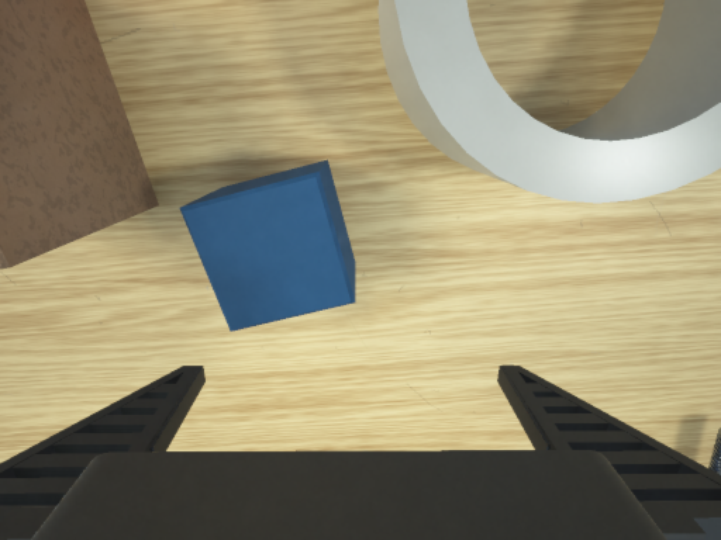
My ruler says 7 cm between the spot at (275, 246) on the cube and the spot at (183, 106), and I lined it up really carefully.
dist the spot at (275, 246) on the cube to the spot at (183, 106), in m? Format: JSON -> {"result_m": 0.07}
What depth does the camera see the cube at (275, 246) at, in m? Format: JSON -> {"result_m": 0.119}
